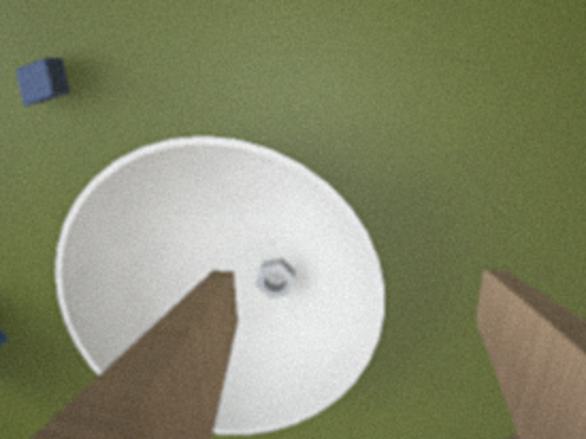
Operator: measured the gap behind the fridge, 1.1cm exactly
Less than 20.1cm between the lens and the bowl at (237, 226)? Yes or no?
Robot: No
